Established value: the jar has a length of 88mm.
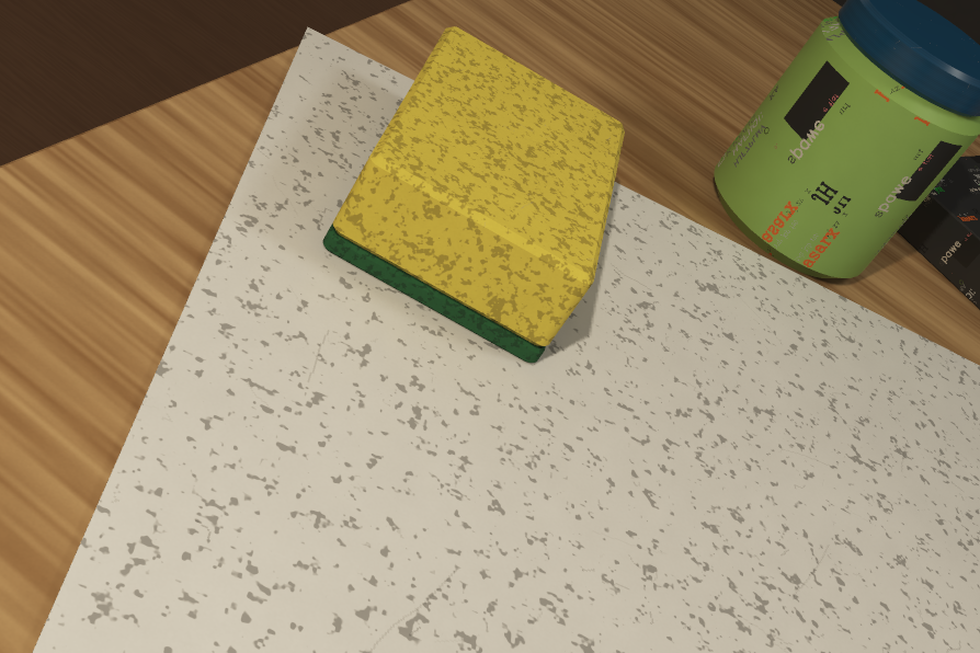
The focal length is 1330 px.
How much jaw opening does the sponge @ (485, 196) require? Around 54mm.
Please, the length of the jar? 88mm.
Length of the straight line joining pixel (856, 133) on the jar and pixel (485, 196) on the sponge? Around 141mm.
